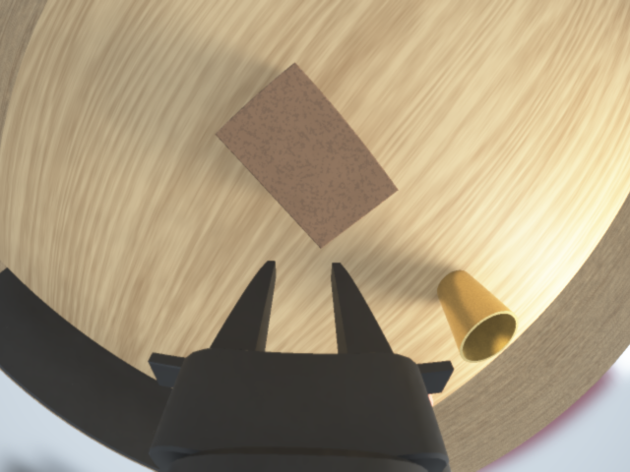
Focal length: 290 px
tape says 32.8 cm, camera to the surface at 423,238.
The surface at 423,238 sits 32.8 cm from the camera.
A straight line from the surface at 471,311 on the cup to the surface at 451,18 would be 31.4 cm long.
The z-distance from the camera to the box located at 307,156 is 19.2 cm.
